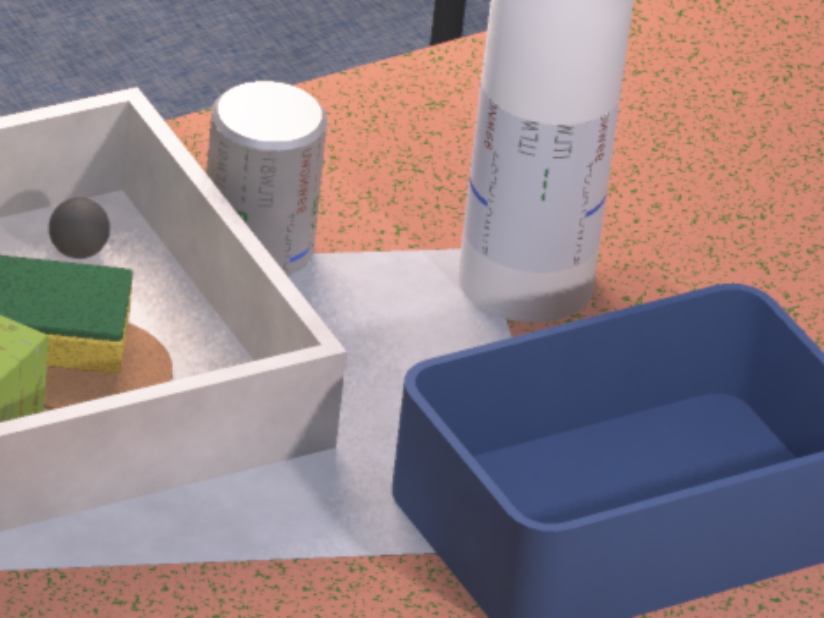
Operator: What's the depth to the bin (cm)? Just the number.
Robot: 331
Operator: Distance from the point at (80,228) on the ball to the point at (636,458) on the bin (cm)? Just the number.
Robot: 39
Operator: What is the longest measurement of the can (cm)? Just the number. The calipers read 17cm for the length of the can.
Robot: 17
